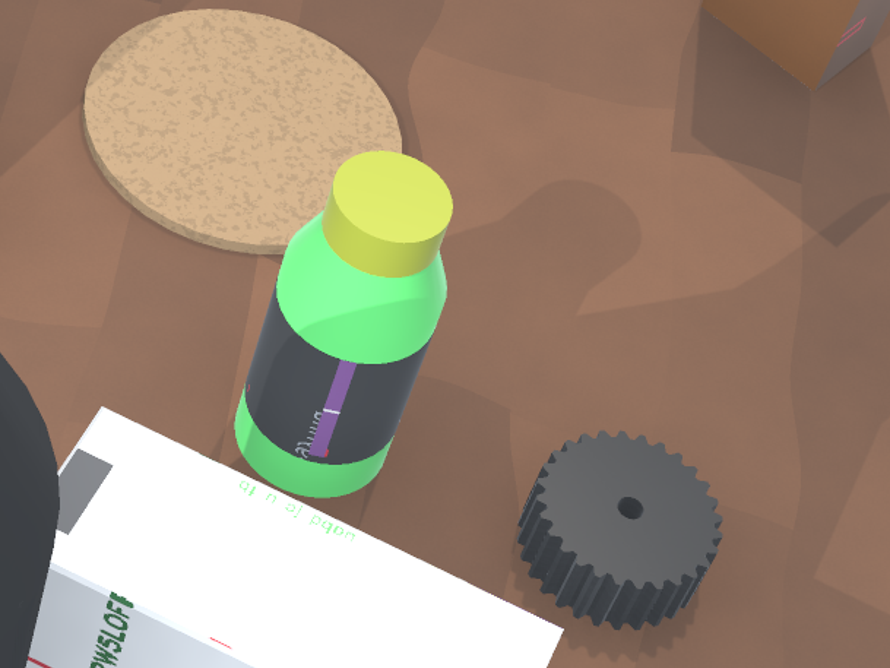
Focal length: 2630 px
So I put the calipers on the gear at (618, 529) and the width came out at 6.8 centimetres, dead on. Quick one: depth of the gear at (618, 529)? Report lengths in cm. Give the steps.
Actual size = 6.8 cm (given)
Endpoints: (532, 487), (704, 573)
Size in pixels = √((704 − 532)² + (573 − 487)²) = 192 px
Distance from the camera = focal length × actual size ÷ size in pixels = 2630 × 6.8 ÷ 192 = 93.1 cm
